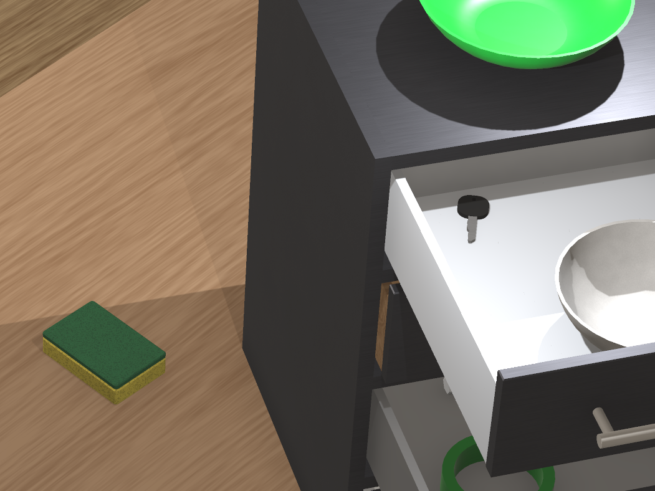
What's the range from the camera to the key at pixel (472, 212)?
2.5m

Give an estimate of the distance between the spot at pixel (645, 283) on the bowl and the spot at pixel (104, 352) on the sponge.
0.63m

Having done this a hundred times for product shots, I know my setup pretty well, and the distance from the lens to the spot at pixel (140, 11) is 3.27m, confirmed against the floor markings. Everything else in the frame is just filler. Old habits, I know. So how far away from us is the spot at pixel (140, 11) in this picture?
3.27m

